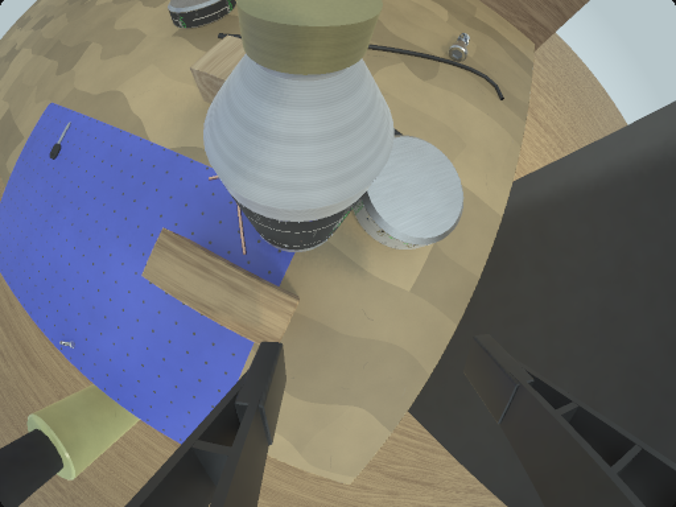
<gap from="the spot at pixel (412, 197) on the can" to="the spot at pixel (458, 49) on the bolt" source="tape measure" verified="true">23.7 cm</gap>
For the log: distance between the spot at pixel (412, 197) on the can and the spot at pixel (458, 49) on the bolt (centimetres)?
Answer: 23.7 cm
